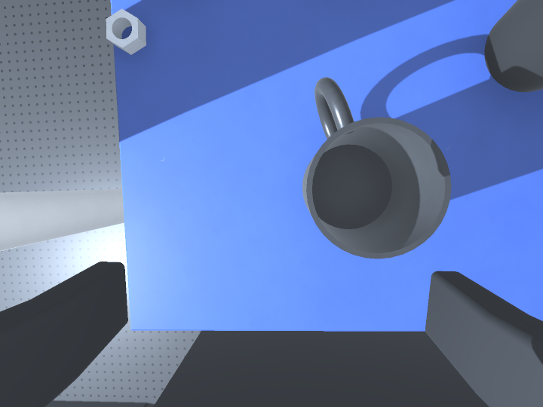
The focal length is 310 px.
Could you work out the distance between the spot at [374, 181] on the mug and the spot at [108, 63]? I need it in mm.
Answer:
About 1069 mm.
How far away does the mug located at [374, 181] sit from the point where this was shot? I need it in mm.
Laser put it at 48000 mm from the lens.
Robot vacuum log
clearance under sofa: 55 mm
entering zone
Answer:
That 48000 mm doesn't fit this picture. I'd estimate 244 mm.
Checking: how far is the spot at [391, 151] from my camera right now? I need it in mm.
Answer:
About 210 mm.
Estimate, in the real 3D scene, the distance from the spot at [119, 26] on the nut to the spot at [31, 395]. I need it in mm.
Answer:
About 269 mm.
